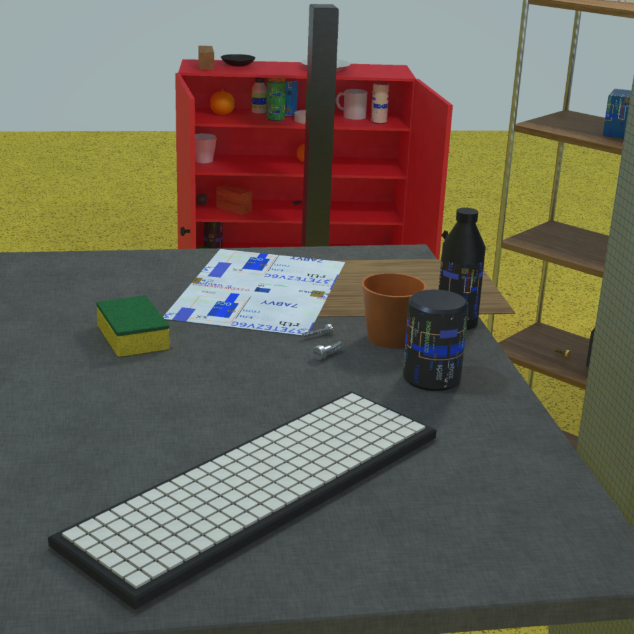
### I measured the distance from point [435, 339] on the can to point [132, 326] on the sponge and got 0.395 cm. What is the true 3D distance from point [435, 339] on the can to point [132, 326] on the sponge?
It looks closer to 0.395 m, so I'd double-check that 0.395 cm.

